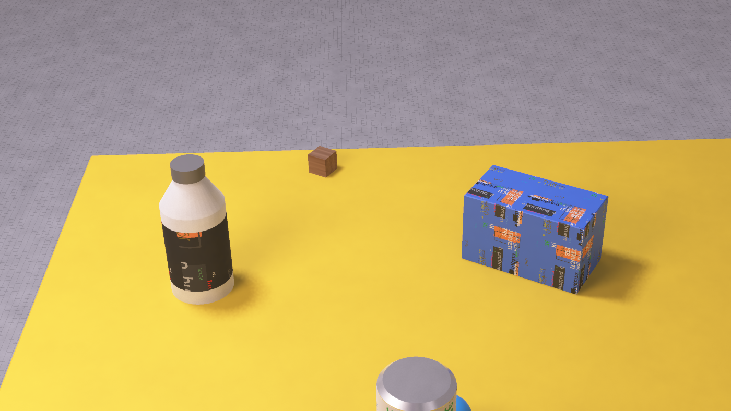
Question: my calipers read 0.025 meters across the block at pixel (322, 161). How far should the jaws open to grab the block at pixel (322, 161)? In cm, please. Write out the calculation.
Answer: Real size = 2.5 cm (as stated)
No estimate is needed, so the answer is 2.5 cm.
